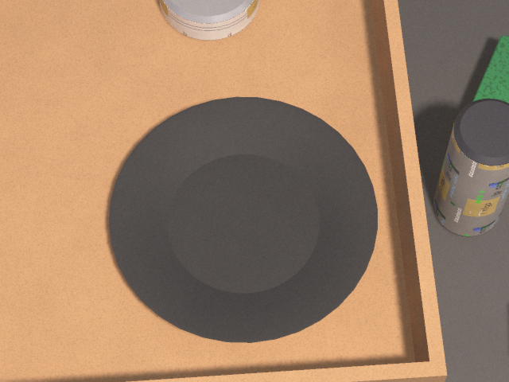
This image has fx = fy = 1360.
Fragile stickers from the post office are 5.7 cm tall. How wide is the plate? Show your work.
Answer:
Distance from the camera ≈ 104.8 cm
Edges: (109, 220), (377, 220)
Apparent span = 377 - 109 = 268 px
True span = distance from the camera * apparent span / focal length = 104.8 * 268 / 1360 = 20.7 cm
